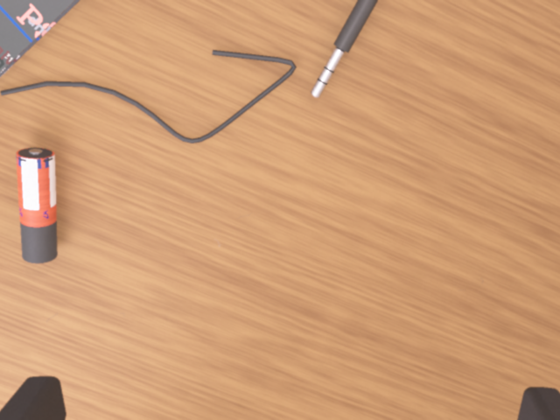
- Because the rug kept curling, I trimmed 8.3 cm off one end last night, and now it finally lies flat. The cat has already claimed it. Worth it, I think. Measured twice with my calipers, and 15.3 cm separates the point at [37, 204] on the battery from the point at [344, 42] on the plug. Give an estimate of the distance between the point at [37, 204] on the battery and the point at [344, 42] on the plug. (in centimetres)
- 15.3 centimeters.
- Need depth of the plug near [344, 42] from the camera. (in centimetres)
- 23 centimeters.
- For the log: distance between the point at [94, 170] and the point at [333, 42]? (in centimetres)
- 12.4 centimeters.
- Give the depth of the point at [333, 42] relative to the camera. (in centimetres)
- 23.7 centimeters.
